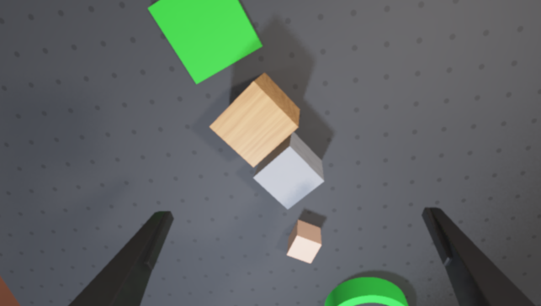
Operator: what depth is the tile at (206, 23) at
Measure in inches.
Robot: Close to 8.6 inches.
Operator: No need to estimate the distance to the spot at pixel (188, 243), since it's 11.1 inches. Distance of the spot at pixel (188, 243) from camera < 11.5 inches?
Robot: yes
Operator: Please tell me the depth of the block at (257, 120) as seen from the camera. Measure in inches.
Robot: The camera is 6.9 inches from the block at (257, 120).
